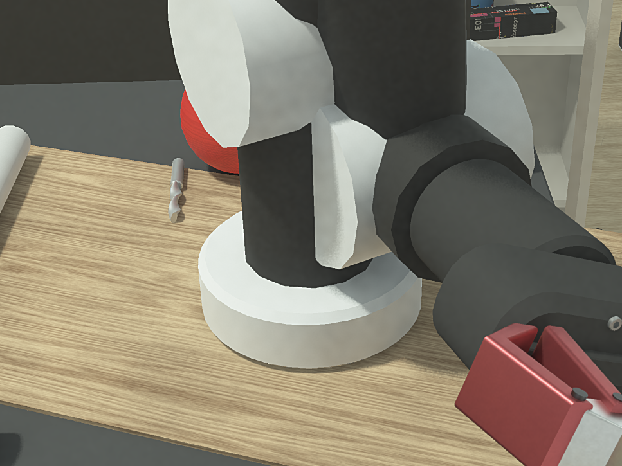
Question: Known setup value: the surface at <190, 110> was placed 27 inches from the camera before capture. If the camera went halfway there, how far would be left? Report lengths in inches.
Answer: 13.5 inches

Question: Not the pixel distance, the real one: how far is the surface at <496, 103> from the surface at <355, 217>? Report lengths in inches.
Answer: Approximately 3.5 inches

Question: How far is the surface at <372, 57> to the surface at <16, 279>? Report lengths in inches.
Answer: Approximately 10.8 inches

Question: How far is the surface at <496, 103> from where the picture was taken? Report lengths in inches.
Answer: Approximately 20.2 inches

